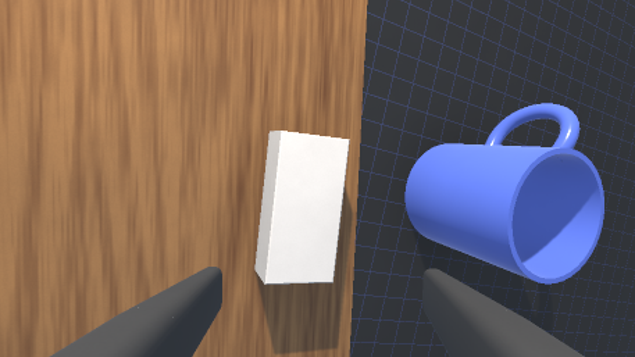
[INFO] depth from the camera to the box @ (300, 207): 22.5 cm
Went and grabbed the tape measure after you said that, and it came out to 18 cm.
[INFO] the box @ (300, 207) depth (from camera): 18 cm
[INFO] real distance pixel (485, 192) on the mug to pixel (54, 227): 18.3 cm
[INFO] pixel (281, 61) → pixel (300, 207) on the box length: 7.2 cm
